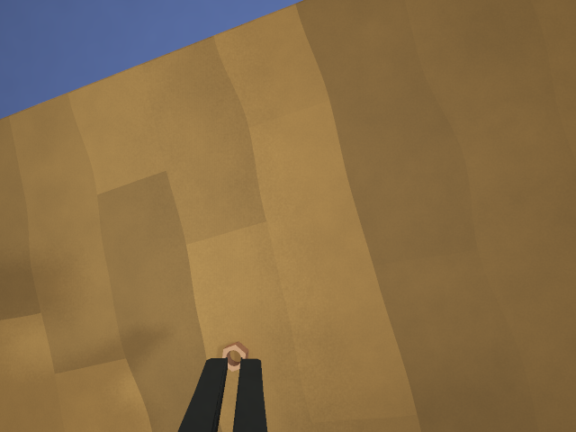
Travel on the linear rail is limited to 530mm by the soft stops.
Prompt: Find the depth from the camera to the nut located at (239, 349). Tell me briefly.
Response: That's 209mm.

